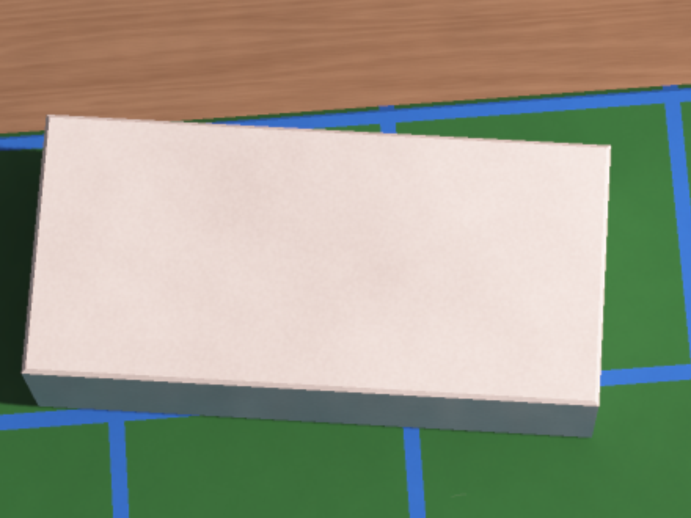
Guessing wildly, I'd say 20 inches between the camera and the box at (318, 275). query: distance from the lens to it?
22.9 inches
